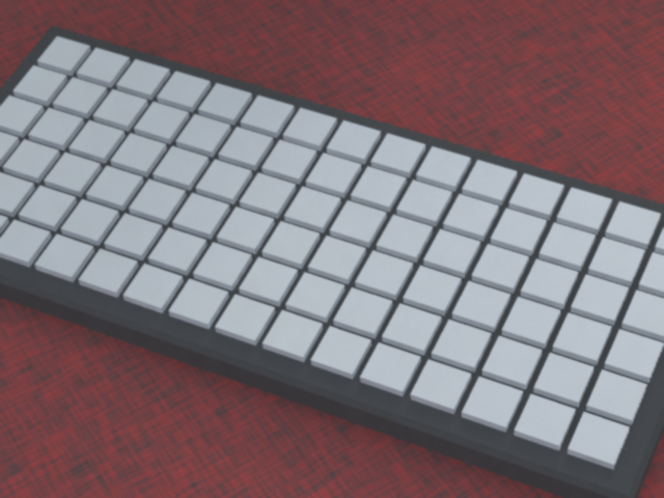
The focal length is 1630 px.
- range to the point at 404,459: 0.565 m
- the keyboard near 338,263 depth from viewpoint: 0.601 m
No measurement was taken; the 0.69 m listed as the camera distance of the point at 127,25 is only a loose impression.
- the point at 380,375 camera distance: 0.568 m
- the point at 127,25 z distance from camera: 0.716 m
